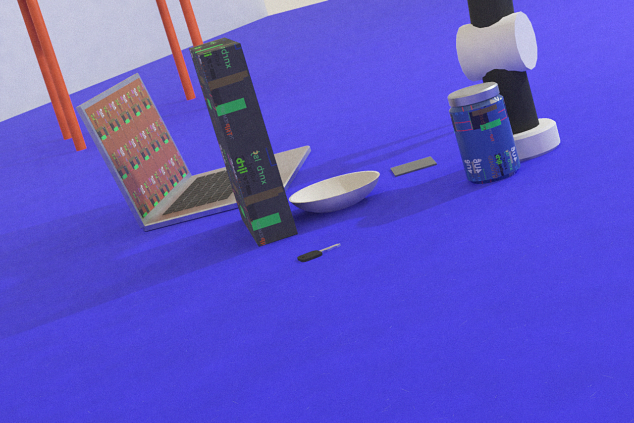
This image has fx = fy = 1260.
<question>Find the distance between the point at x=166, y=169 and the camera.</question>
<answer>2.2 m</answer>
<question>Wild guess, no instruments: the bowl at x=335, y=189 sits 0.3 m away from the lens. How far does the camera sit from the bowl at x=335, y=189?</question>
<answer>1.8 m</answer>
